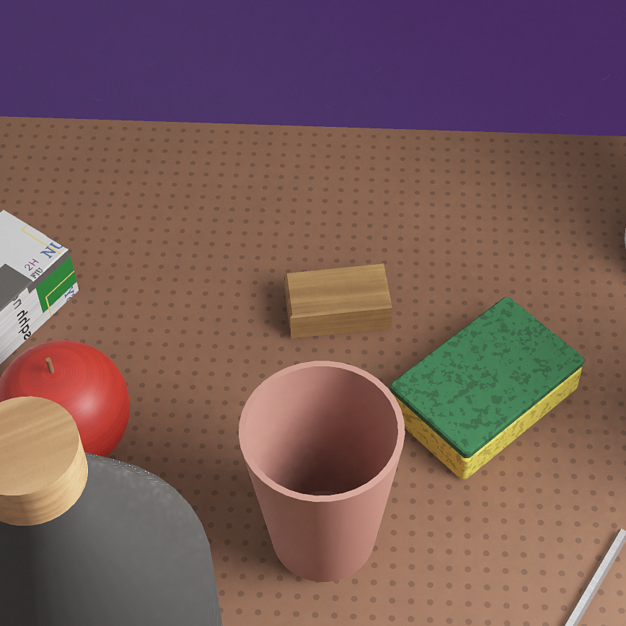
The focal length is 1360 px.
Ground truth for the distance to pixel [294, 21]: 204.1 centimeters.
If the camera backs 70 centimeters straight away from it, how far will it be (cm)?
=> It works out to 274.1 centimeters.
